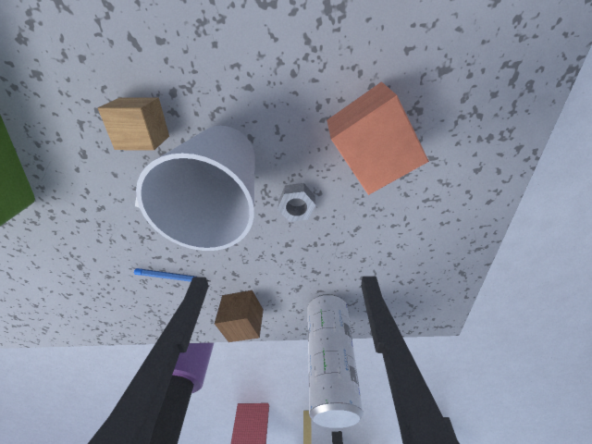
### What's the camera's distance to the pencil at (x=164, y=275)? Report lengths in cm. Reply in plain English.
Looks like 34.5 centimetres.

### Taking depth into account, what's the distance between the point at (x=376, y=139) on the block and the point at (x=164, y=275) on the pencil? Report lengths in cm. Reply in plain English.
About 29 centimetres.

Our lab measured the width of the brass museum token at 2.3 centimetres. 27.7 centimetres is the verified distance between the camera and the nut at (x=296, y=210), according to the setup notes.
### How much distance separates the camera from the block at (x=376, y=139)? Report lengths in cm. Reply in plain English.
That's 19.4 centimetres.

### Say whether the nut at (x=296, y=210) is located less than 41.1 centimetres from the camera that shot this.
Yes

